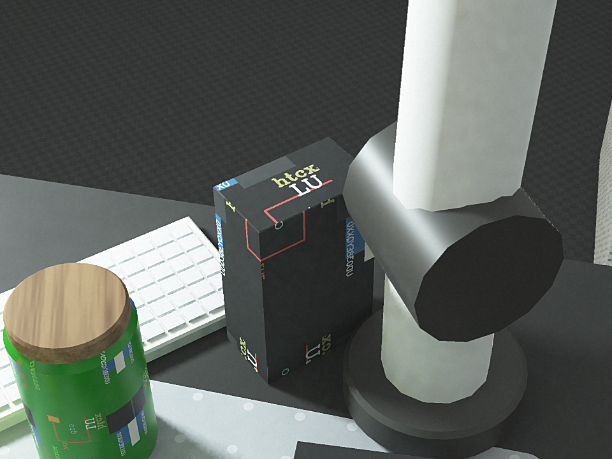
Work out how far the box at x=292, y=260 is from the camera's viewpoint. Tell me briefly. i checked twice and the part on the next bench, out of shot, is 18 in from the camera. It's 30.4 in away.
